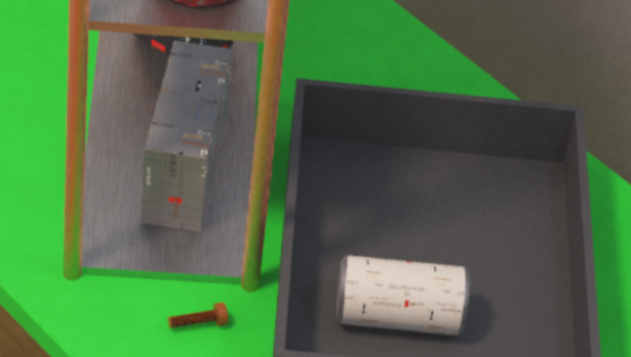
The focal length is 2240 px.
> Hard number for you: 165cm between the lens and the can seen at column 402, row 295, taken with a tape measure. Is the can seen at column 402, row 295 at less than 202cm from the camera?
yes
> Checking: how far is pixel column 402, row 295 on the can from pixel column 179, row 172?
20cm
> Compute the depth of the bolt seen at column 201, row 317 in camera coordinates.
166cm from the camera.
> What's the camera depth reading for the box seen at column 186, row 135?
That's 170cm.
